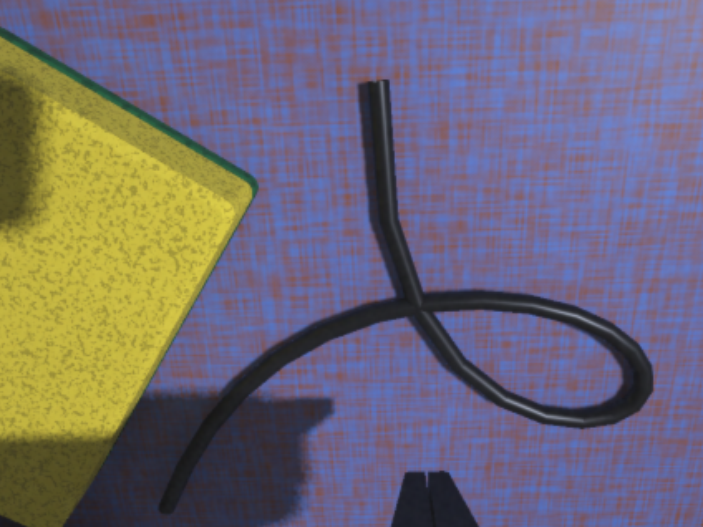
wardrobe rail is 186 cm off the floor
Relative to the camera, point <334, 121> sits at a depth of 14 cm.
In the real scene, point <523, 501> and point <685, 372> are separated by 7 cm, point to point.
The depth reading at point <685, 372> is 16 cm.
